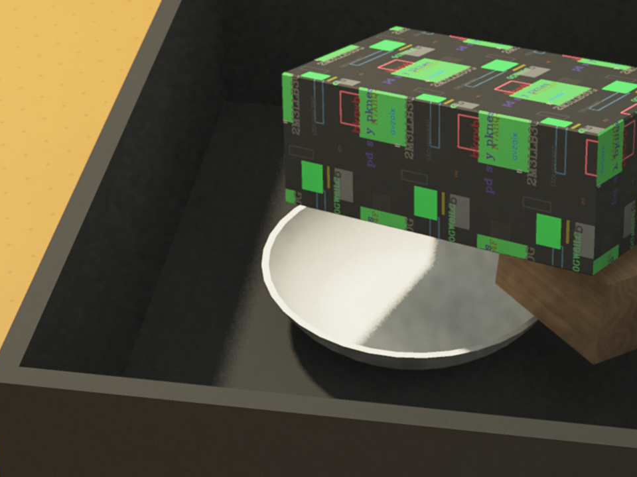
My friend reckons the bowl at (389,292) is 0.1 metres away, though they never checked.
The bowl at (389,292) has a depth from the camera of 0.91 metres.
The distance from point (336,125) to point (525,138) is 0.1 metres.
